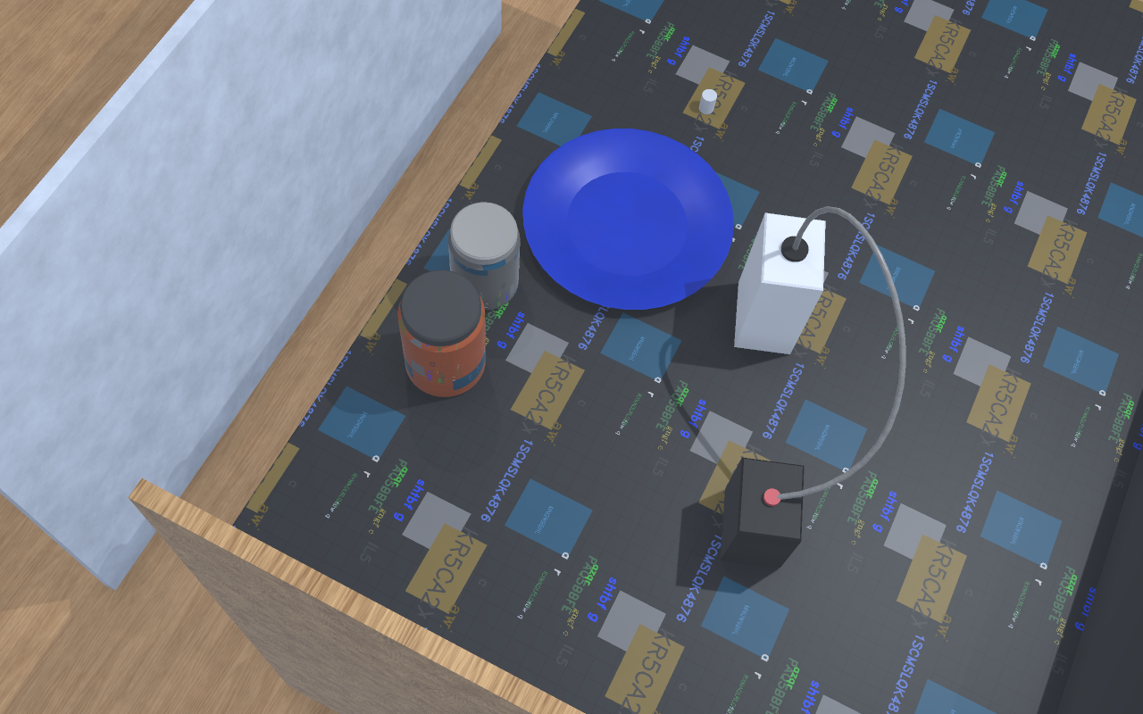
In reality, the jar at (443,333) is 8 cm wide.
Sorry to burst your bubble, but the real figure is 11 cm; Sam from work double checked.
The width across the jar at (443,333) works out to 11 cm.
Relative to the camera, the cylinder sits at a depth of 196 cm.
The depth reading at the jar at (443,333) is 159 cm.
